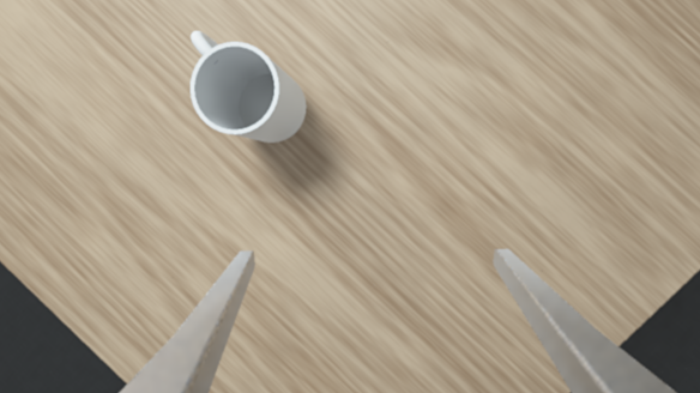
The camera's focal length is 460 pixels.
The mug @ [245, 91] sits 44 centimeters from the camera.
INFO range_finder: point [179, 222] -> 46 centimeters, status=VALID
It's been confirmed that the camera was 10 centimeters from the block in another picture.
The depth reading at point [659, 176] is 41 centimeters.
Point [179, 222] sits 46 centimeters from the camera.
